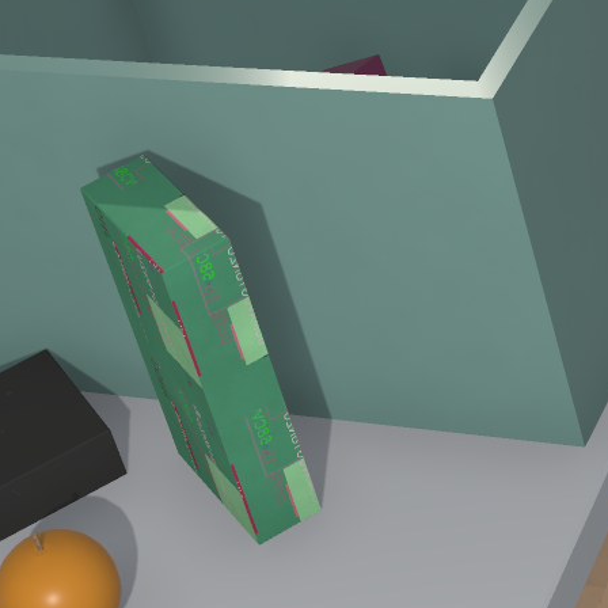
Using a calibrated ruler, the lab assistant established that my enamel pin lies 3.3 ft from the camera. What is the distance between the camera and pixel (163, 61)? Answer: It's 6.1 ft away.
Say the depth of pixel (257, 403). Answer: Roughly 5 ft from the viewpoint.
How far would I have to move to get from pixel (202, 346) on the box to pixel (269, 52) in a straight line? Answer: Roughly 1.2 ft.
